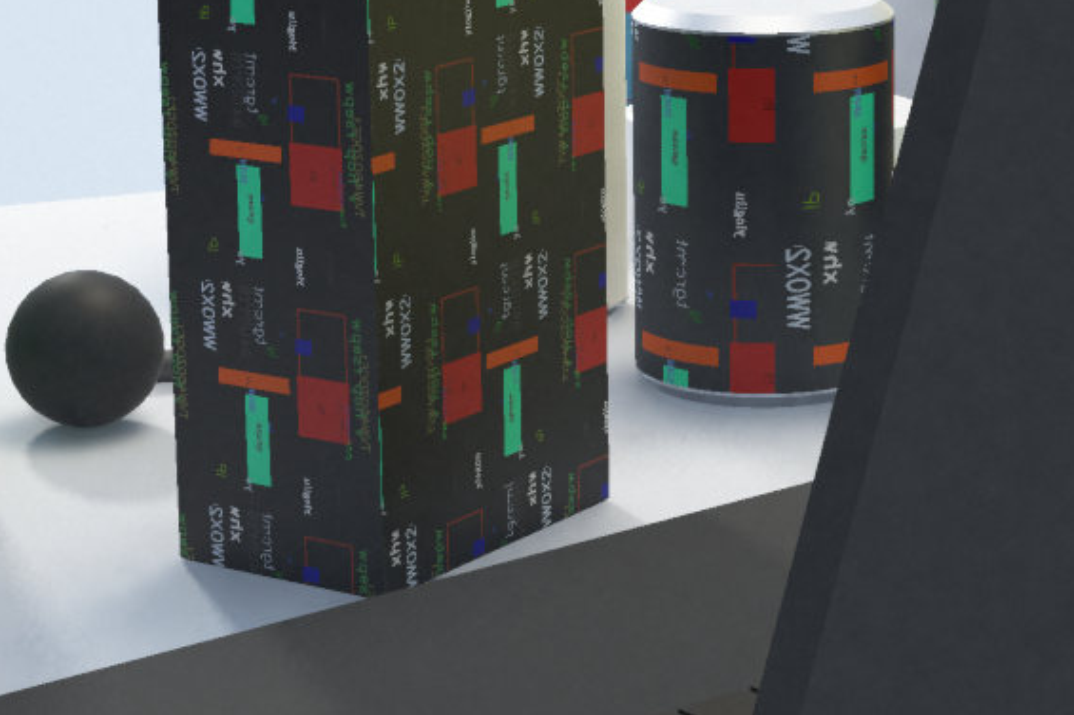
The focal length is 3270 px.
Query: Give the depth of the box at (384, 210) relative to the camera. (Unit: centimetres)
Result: Roughly 73.3cm
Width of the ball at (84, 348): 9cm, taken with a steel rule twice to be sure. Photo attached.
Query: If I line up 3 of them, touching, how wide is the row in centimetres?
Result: 27cm
